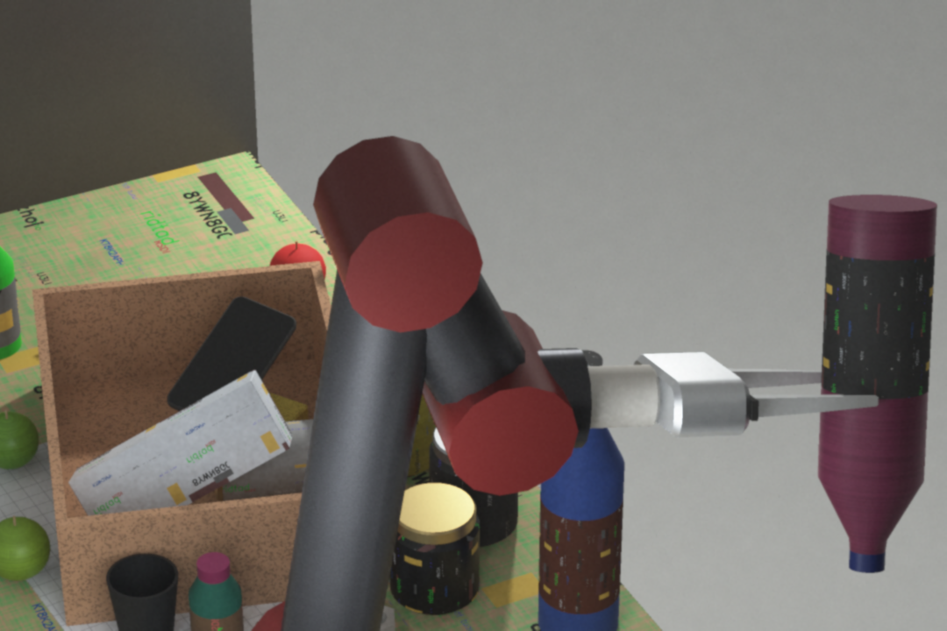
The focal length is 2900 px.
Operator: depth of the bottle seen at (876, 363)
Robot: Estimated at 2.36 m.
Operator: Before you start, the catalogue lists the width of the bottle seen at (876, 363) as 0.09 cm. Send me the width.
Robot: It looks closer to 0.09 m, so I'd double-check that 0.09 cm.
